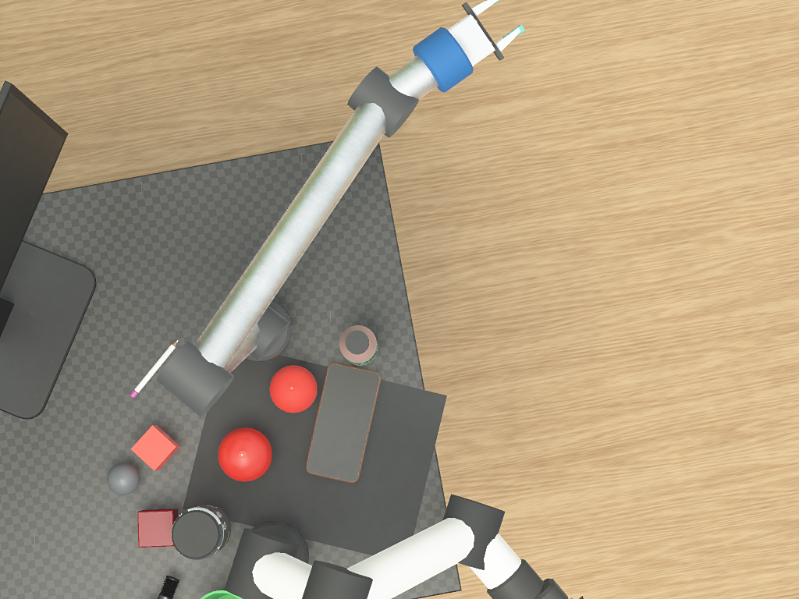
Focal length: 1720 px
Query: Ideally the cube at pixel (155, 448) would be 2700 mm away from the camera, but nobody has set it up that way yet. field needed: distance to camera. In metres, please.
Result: It's about 2.24 metres away.
